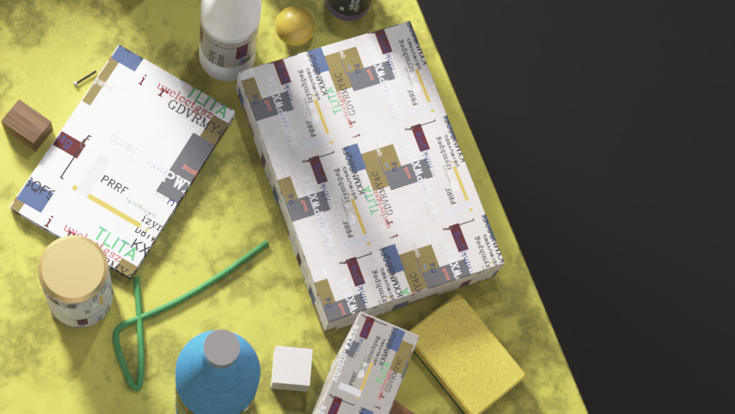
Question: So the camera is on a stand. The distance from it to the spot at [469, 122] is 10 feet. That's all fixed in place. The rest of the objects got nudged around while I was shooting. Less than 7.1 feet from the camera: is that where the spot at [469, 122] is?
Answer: No.

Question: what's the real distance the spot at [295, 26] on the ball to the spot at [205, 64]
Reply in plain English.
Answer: Straight line: 0.4 feet.

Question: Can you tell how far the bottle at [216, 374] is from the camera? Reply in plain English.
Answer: The camera is 5.4 feet from the bottle at [216, 374].

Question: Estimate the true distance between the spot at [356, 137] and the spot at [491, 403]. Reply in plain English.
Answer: I get 1.2 feet.

